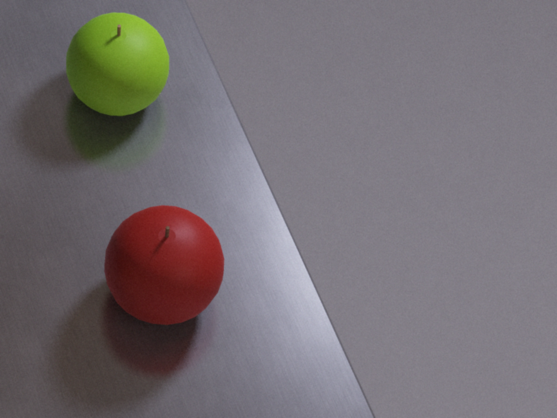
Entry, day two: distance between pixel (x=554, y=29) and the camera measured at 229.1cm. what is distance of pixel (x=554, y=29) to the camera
229.1cm
